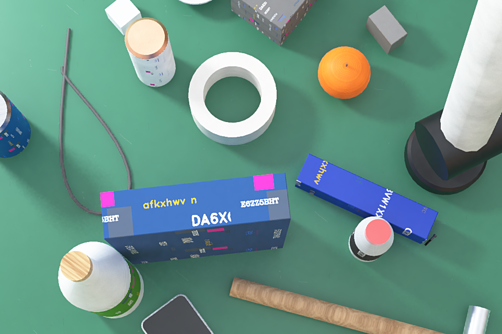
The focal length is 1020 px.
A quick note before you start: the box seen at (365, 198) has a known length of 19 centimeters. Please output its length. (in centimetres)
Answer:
19
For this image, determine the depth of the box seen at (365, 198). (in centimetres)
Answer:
136.7
